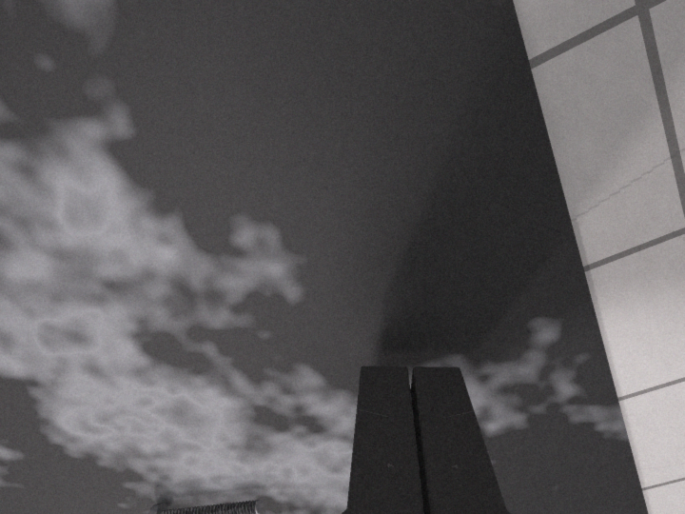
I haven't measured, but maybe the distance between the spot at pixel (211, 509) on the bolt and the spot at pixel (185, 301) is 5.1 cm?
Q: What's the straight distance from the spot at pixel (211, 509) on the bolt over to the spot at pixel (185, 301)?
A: about 5.7 cm
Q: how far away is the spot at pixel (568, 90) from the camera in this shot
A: about 6.5 cm
